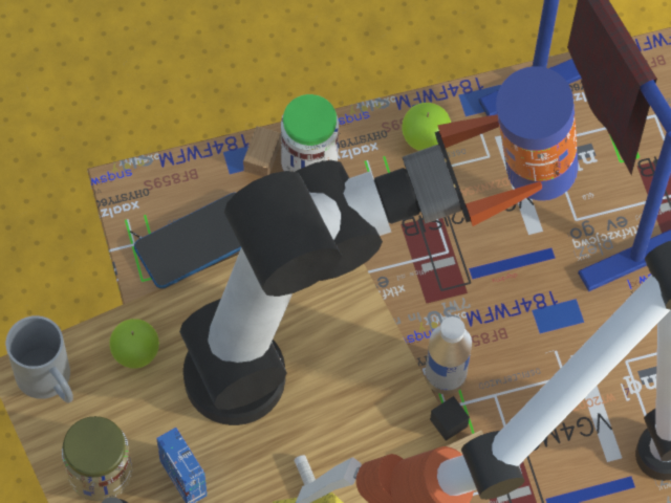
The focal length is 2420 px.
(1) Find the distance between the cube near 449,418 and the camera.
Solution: 3.07 m
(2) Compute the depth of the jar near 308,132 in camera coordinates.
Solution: 3.13 m
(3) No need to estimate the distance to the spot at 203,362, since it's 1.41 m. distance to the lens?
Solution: 1.41 m
